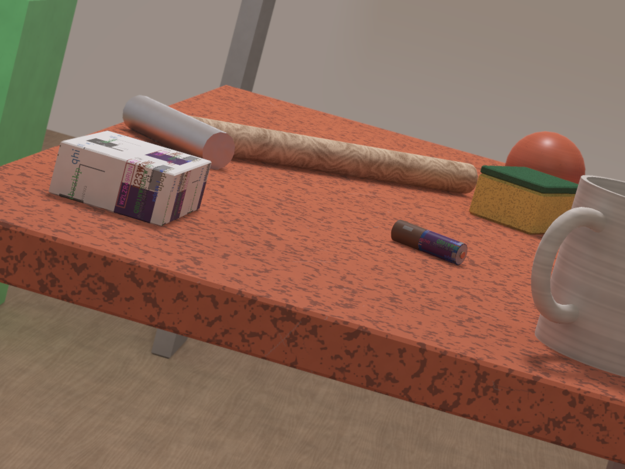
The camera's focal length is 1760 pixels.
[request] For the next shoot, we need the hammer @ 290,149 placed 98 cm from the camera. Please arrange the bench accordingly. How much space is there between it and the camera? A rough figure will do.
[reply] 131 cm
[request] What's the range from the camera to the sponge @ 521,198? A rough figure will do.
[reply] 132 cm
